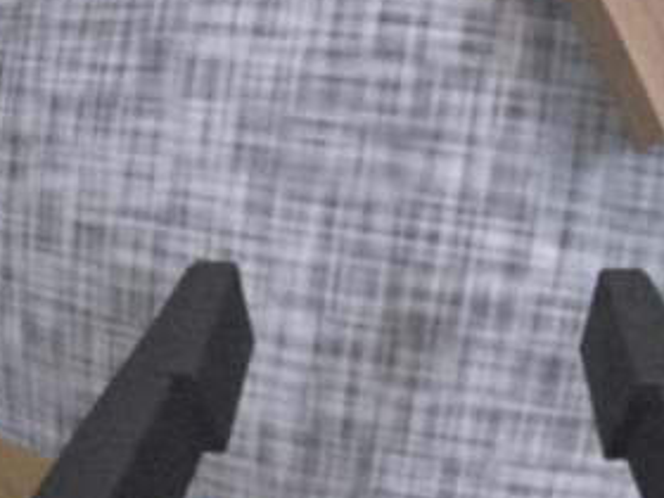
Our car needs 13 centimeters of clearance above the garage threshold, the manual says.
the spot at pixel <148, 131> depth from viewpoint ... 21.7 centimeters
